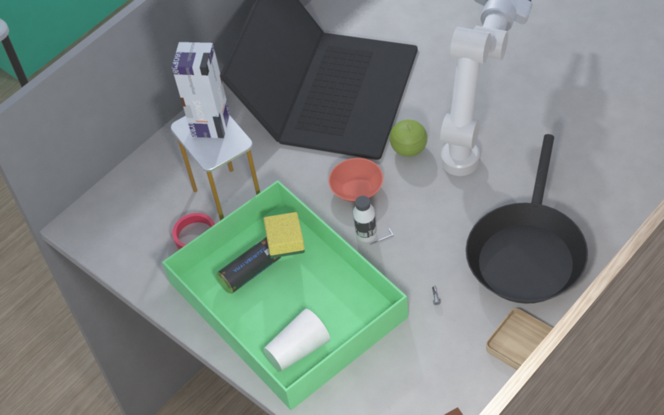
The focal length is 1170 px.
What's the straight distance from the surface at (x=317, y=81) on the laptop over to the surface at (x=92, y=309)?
0.77 m.
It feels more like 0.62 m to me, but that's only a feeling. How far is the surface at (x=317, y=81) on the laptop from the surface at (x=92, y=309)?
0.77 m.
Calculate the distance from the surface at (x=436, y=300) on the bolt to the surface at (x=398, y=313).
0.09 m.
